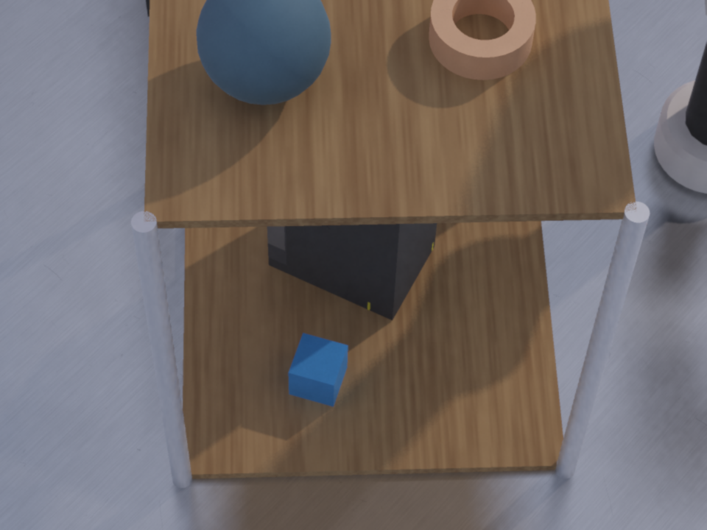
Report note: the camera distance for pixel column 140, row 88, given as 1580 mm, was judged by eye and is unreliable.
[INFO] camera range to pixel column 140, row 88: 1311 mm
